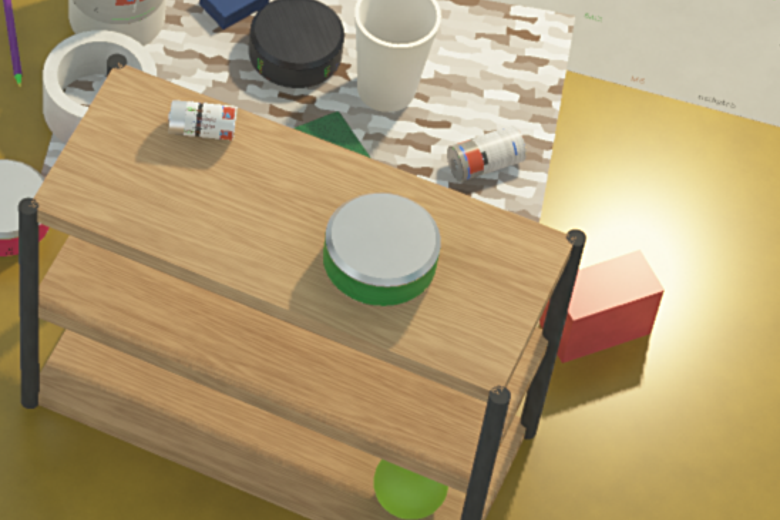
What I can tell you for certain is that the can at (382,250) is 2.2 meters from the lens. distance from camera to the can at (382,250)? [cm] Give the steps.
Depth ≈ 220.0 cm (your figure)
Answer: 220.0 cm
